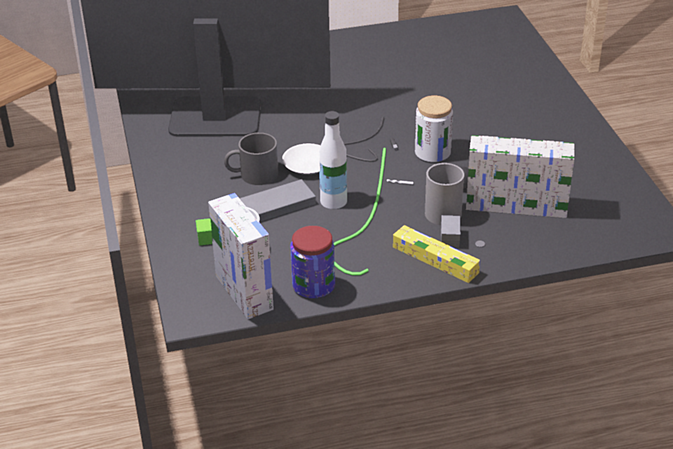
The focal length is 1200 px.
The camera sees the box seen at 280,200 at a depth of 2.7 m.
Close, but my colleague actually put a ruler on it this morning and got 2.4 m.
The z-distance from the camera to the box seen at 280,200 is 2.4 m.
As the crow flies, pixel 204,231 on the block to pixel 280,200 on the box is 0.2 m.
